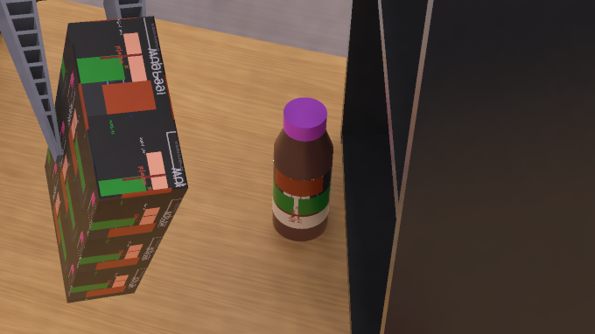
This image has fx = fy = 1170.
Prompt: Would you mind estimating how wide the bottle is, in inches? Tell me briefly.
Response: roughly 1.6 inches

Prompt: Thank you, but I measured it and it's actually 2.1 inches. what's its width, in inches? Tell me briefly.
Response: 2.1 inches wide.

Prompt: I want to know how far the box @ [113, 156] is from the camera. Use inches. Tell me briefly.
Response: 25.9 inches from the camera.

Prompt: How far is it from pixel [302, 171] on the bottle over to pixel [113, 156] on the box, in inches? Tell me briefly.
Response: I get 16.6 inches.

